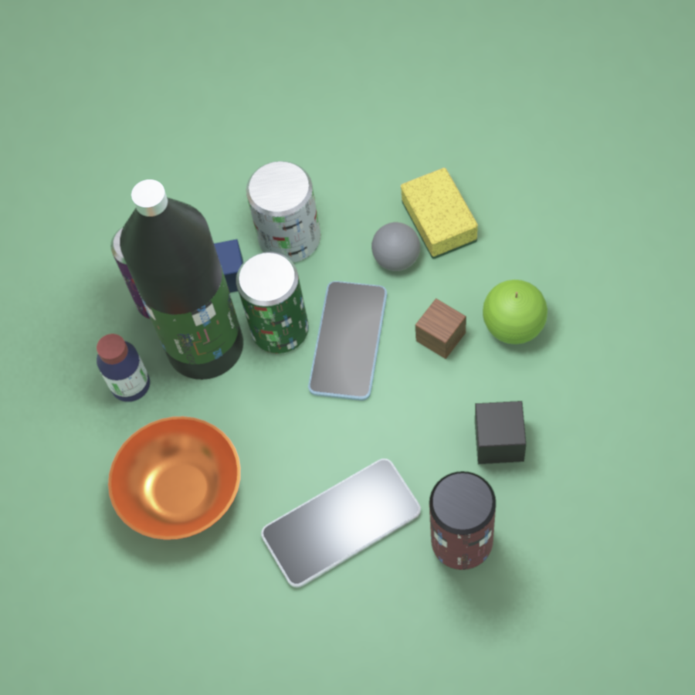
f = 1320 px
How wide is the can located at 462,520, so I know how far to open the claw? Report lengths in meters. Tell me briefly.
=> It measures about 0.06 meters.
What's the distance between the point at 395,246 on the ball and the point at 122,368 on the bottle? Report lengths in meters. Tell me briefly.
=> Just about 0.33 meters.
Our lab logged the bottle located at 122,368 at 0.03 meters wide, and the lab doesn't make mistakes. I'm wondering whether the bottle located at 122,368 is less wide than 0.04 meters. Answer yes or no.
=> yes
